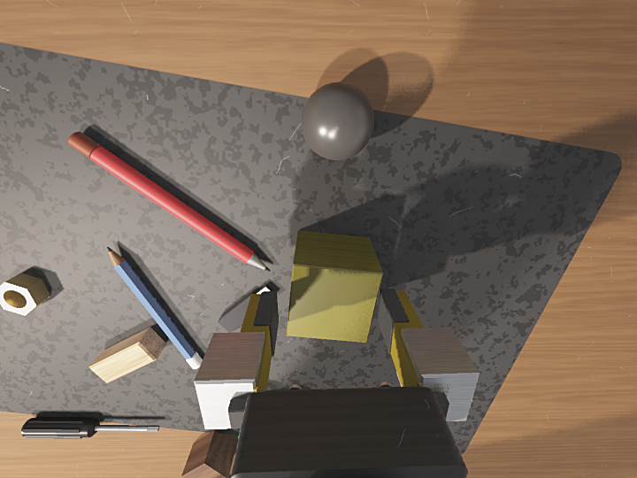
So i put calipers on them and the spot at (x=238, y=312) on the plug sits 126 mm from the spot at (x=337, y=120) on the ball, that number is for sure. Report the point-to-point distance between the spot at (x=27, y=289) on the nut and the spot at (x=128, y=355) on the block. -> Roughly 67 mm.
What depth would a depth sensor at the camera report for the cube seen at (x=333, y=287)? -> Roughly 140 mm.
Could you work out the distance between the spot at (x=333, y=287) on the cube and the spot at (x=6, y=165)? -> Roughly 177 mm.
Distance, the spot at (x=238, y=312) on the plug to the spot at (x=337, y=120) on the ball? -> 126 mm.
